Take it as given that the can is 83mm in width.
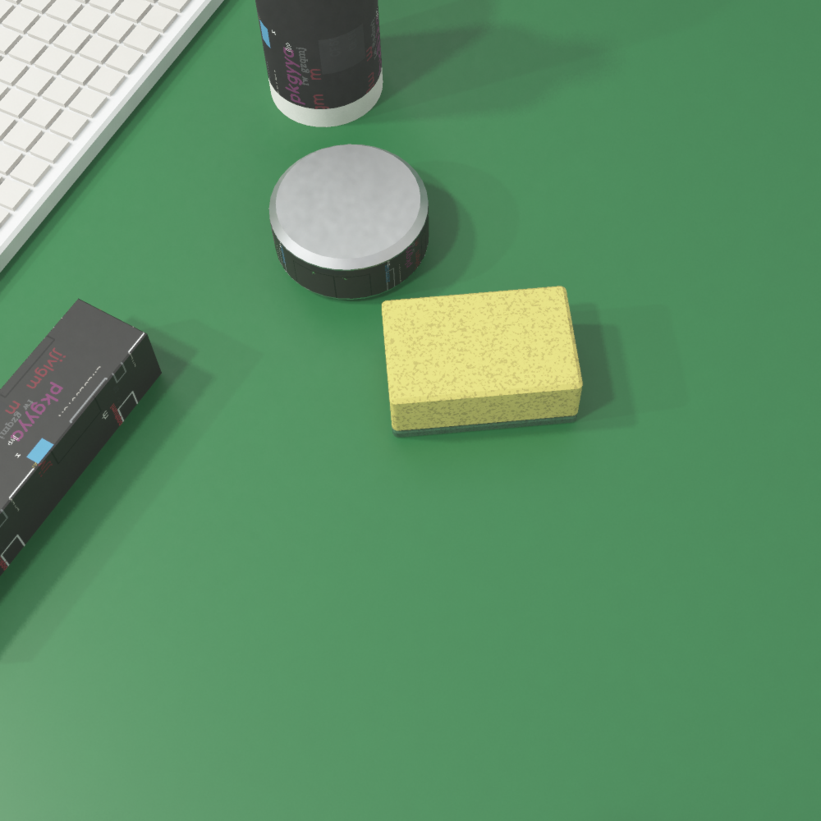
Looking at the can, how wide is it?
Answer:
83mm.
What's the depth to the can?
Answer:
~678mm.
